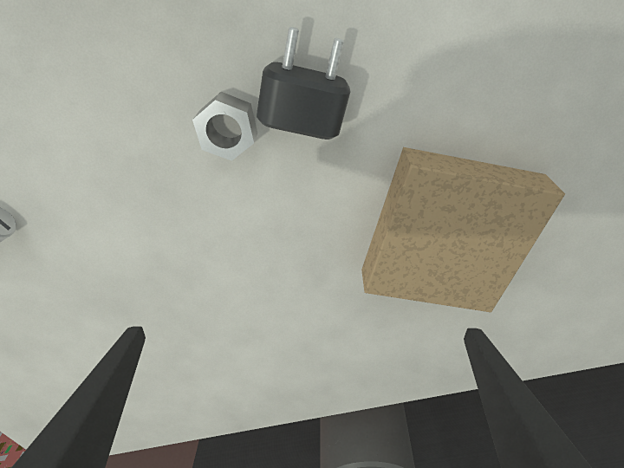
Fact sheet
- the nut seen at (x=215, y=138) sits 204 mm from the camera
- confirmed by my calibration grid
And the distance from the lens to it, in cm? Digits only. 20.4
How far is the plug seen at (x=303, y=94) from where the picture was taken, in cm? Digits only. 17.4
